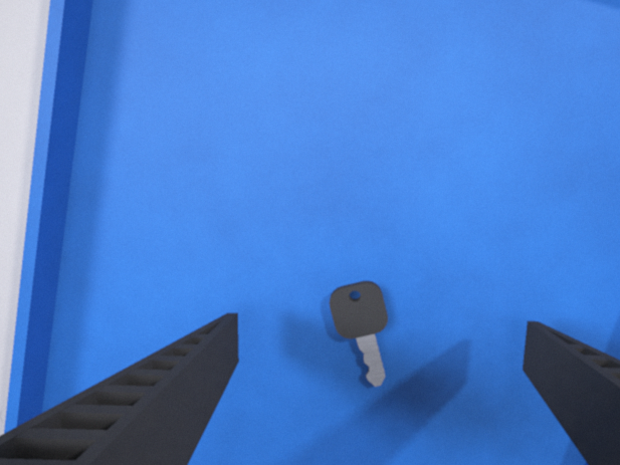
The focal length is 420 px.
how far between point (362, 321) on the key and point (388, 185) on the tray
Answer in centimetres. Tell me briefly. Looks like 4.7 cm.
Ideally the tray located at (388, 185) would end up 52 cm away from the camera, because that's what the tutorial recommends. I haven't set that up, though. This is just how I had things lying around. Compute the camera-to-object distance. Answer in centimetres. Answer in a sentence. I'd say 13.5 cm.
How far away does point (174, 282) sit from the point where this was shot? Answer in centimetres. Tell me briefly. Around 14.8 cm.
